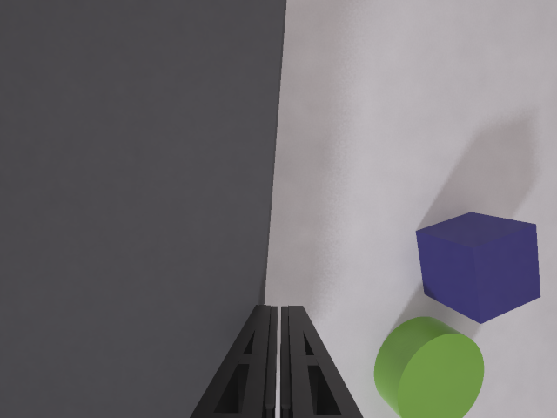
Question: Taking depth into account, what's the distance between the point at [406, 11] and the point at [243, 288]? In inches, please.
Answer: 6.5 inches

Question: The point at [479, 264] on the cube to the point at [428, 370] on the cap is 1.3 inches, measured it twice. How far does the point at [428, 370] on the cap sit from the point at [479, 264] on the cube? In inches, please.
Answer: 1.3 inches

